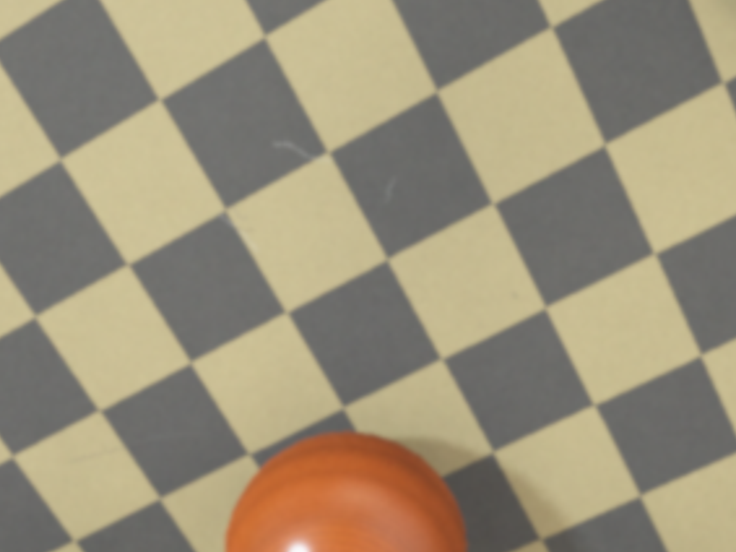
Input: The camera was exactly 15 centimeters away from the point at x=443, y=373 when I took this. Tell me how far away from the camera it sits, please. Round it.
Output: 15 centimeters
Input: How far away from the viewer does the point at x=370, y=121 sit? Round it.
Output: 14 centimeters
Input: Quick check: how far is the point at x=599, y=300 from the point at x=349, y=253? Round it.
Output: 5 centimeters
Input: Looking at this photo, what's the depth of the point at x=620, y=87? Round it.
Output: 14 centimeters
